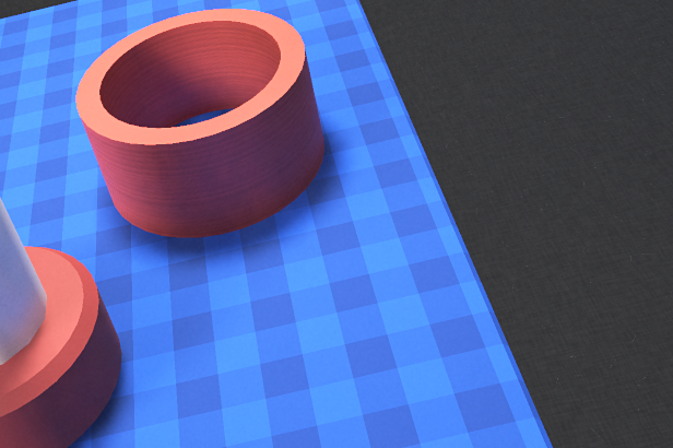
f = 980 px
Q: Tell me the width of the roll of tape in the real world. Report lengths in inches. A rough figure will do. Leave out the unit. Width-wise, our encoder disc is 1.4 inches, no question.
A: 4
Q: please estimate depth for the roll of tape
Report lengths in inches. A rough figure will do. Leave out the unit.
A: 14
